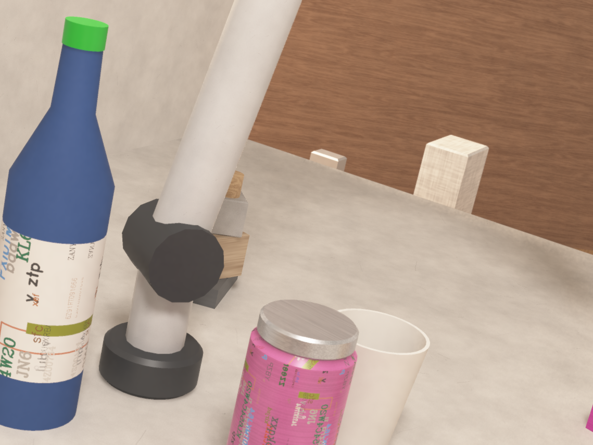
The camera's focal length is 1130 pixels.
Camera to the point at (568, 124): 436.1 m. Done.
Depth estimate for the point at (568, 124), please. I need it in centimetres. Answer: That 436.1 m doesn't fit this picture. I'd estimate 436.1 cm.
